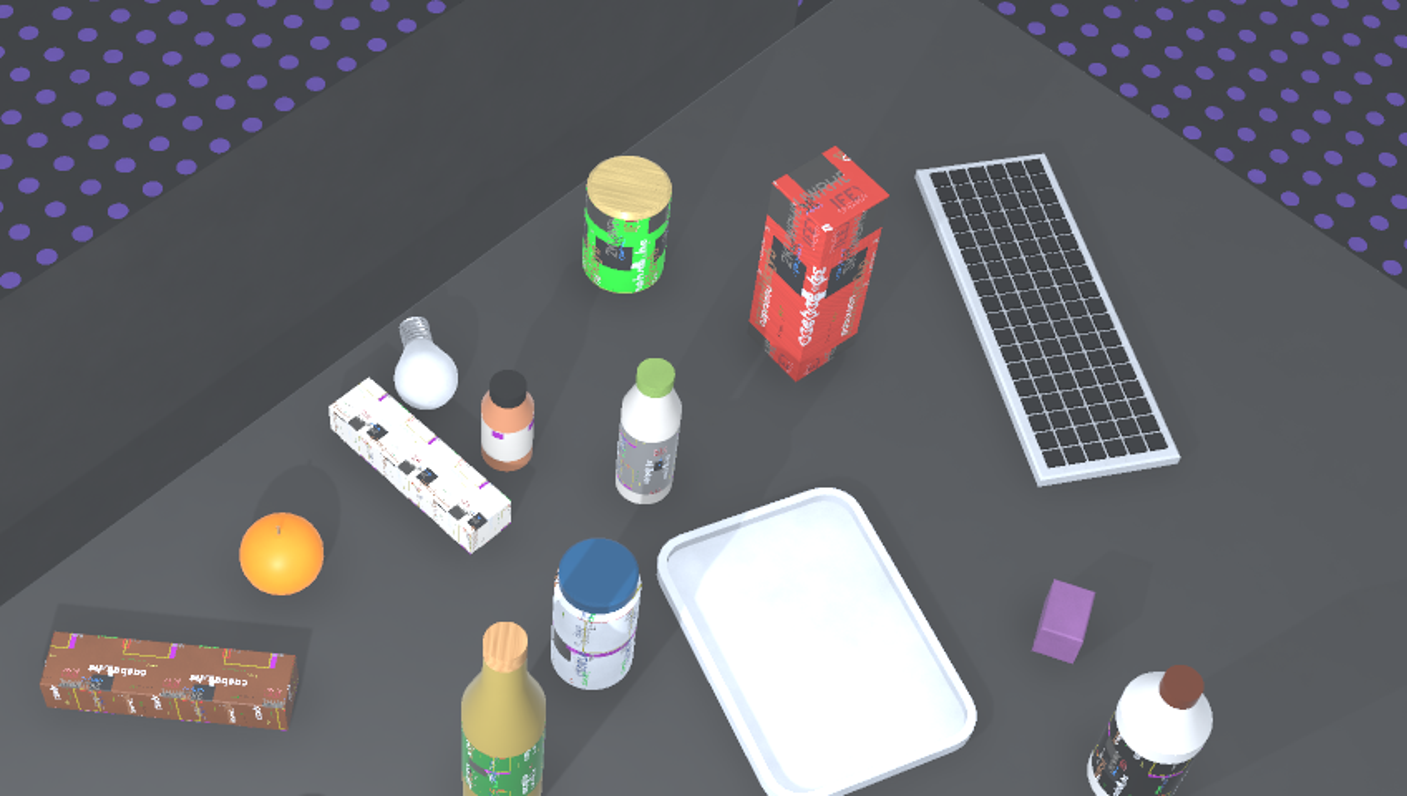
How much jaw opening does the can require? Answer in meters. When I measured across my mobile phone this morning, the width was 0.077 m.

0.07 metres

